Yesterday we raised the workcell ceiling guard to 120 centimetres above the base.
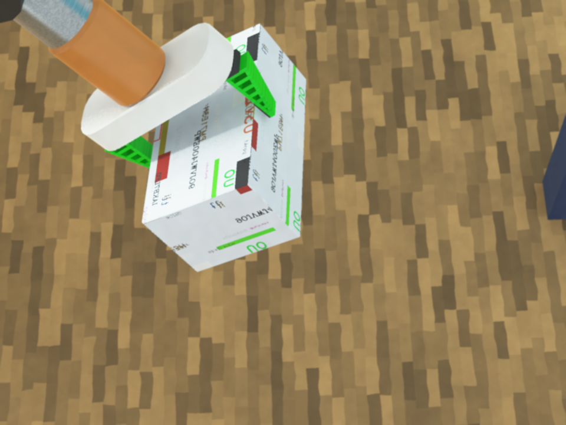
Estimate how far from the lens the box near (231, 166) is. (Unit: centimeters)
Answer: 79.9 cm
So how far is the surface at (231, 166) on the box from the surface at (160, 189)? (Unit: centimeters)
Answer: 6.1 cm
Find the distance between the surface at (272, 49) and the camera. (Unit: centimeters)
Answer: 88.2 cm
